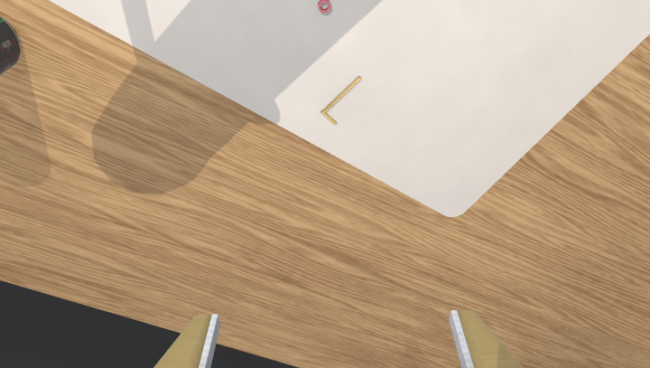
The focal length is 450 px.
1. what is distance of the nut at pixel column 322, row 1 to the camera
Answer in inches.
approximately 14.4 inches
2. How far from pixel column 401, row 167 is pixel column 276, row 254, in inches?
approximately 7.1 inches
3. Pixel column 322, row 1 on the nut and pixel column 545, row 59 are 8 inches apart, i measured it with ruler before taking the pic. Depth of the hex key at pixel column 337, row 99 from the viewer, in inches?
approximately 16.4 inches
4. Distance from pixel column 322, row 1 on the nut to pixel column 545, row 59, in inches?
8 inches
